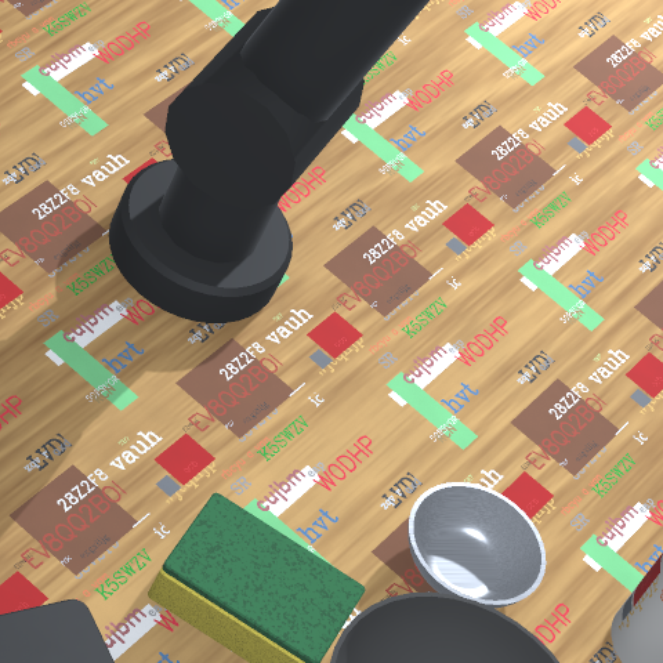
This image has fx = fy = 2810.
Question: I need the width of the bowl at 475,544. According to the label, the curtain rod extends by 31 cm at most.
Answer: 9 cm

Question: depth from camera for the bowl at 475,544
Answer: 173 cm

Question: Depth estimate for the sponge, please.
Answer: 161 cm

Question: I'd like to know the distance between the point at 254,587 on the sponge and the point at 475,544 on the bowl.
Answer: 18 cm

